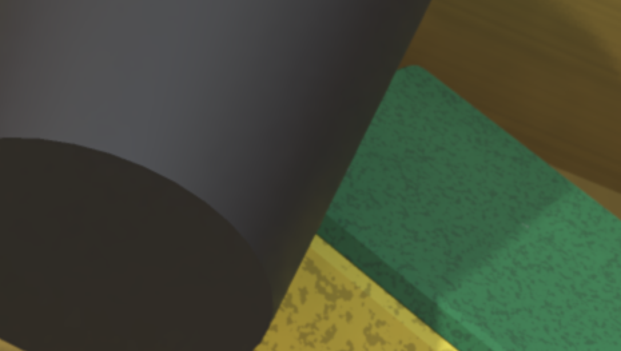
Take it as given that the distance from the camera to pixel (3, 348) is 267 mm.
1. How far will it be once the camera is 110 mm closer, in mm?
157 mm
